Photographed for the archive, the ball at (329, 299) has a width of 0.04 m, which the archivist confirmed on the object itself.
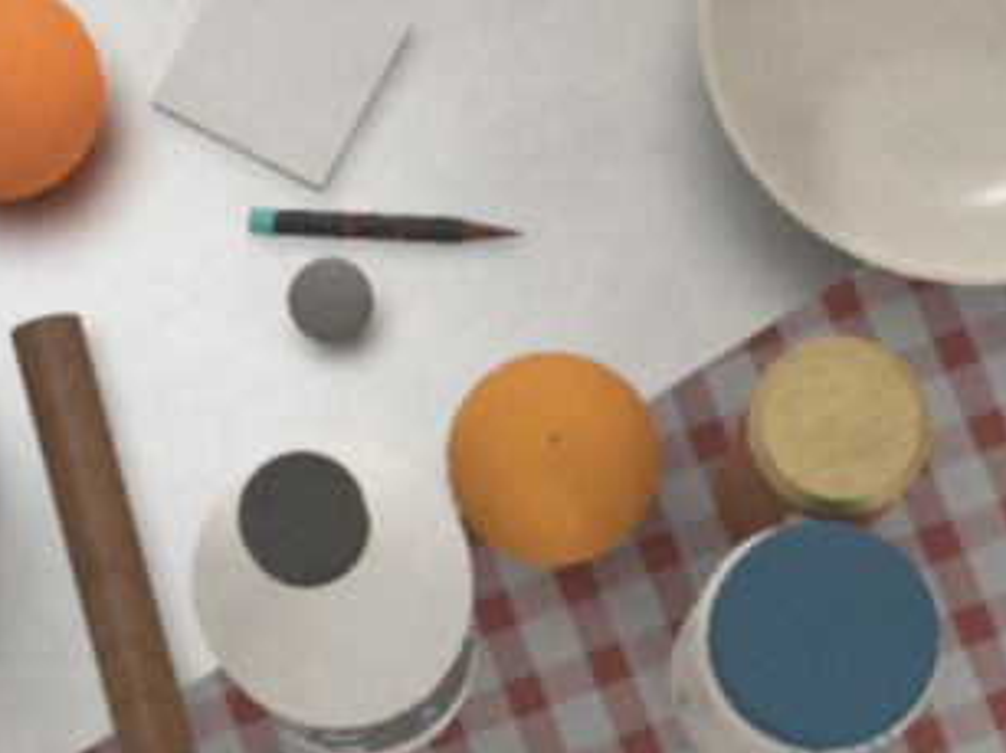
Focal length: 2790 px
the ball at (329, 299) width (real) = 0.04 m
